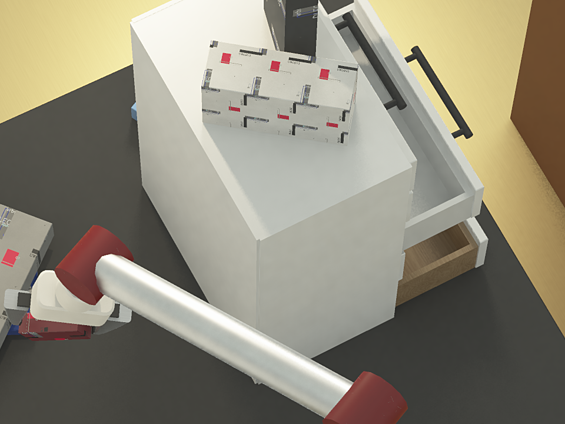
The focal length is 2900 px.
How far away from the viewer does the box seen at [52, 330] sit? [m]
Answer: 3.53m.
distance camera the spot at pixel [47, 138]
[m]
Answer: 3.84m.
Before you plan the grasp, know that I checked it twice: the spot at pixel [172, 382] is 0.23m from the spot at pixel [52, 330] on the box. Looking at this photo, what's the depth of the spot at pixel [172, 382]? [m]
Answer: 3.64m.
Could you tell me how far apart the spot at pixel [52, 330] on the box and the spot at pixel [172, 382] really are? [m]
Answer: 0.23m.
